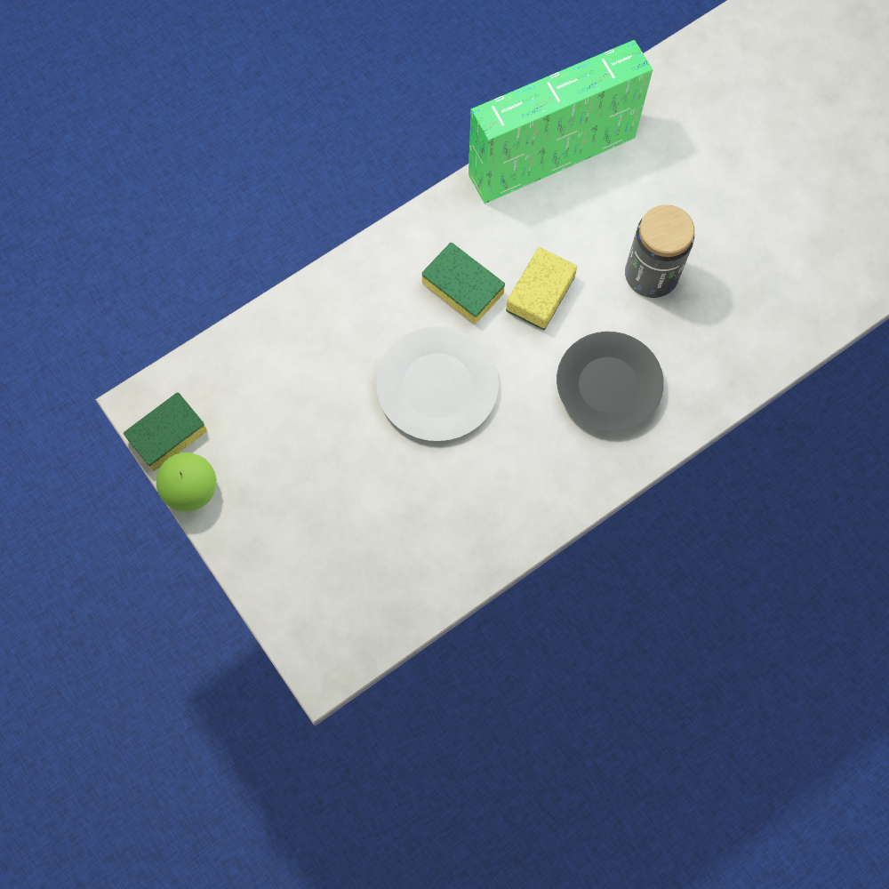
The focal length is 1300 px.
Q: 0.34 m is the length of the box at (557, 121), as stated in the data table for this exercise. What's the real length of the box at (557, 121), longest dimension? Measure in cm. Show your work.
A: True size = 34.0 cm (from the question)
No estimate is needed, so the answer is 34.0 cm.
